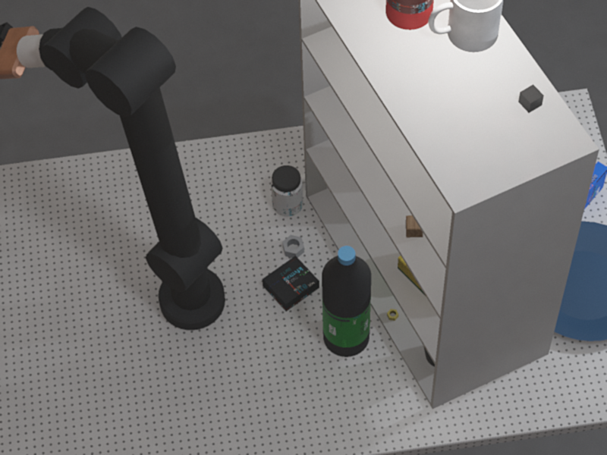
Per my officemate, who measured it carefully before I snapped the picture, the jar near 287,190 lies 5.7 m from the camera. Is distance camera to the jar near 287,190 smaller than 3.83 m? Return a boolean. false
